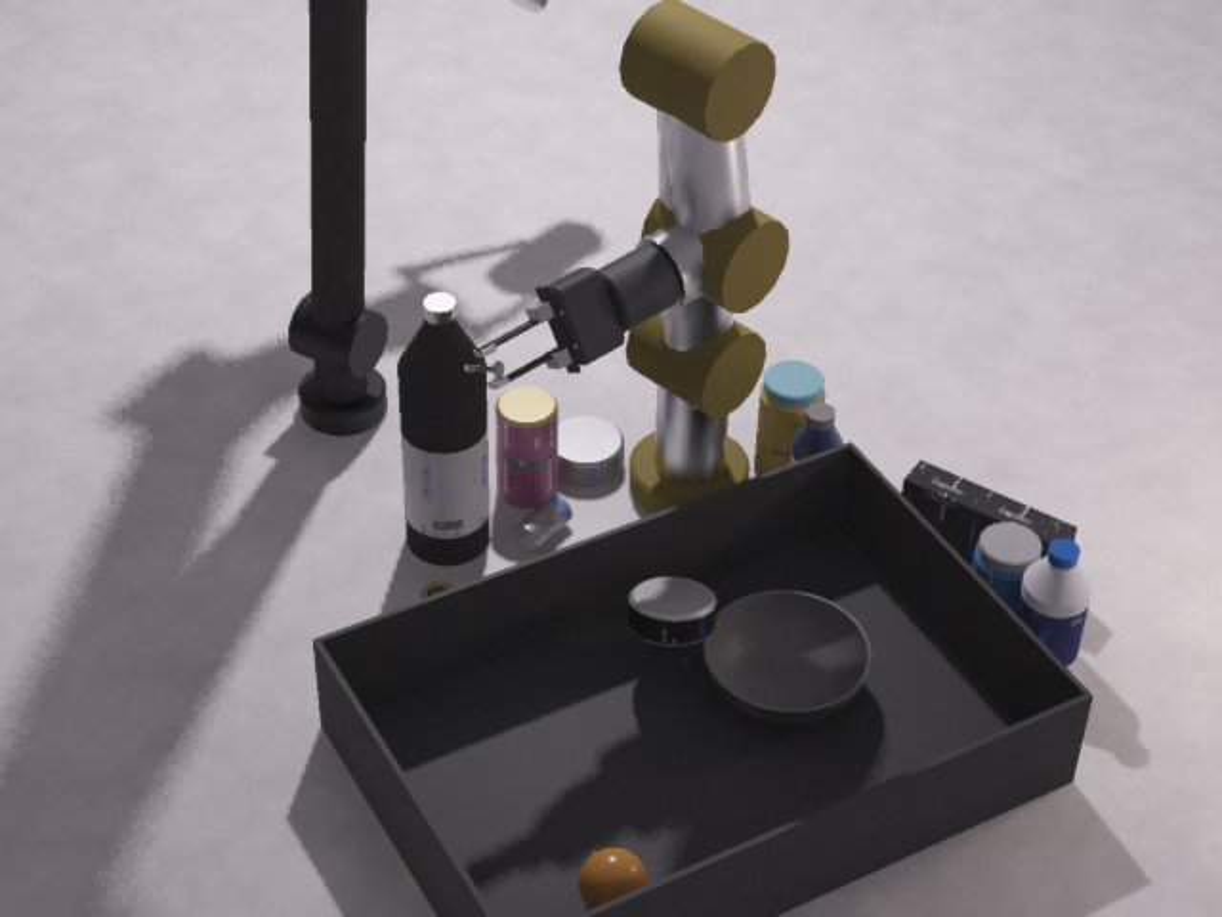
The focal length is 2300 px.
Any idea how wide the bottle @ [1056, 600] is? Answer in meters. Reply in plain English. 0.07 metres or so.
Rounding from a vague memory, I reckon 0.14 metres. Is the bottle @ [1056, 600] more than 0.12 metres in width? No
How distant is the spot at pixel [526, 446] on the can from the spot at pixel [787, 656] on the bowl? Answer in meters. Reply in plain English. Around 0.35 metres, point to point.
